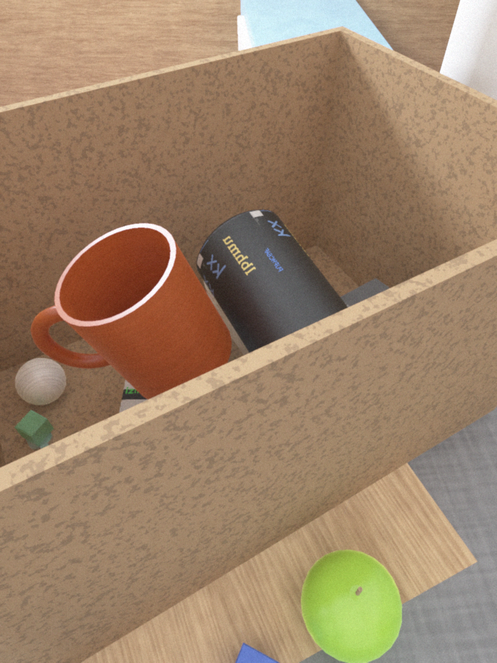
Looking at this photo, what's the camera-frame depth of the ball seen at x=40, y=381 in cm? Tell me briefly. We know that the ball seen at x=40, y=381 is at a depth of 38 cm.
It's 38 cm away.
